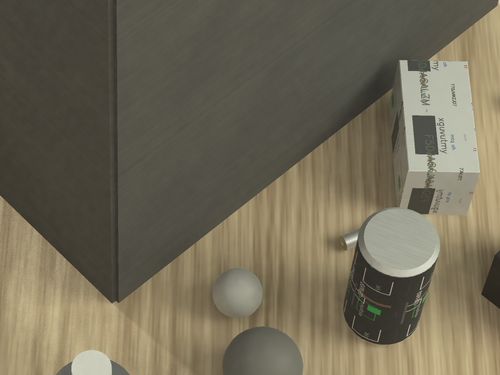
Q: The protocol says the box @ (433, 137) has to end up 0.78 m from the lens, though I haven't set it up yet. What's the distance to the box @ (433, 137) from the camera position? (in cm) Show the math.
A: Physical size ≈ 13.9 cm
Edge pixels: (428, 60), (440, 214)
Apparent size = √((440 - 428)² + (214 - 60)²) = 154 px
Focal length ≈ 1690 px
Distance from the camera = focal length × physical size / apparent size = 1690 × 13.9 / 154 = 152.5 cm
